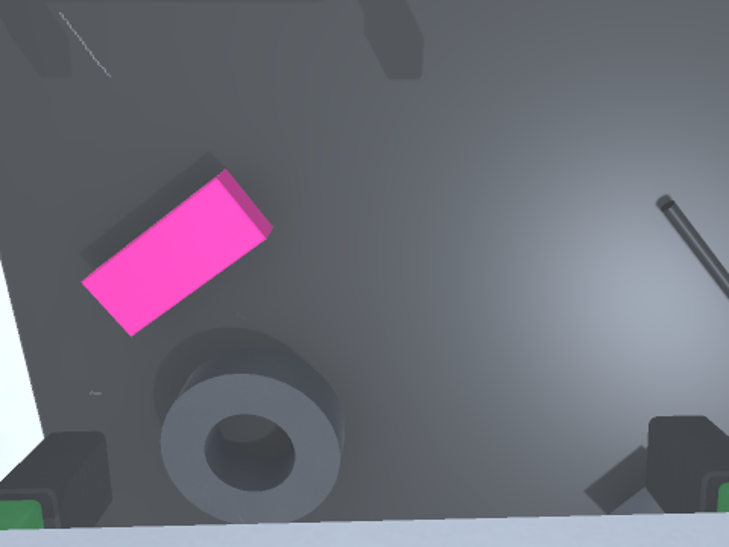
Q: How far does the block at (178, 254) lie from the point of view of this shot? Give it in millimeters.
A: 231
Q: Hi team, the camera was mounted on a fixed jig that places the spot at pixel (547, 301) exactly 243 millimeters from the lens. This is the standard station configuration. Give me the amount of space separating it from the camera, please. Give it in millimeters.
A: 243
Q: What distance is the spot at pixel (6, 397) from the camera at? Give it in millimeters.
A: 1347
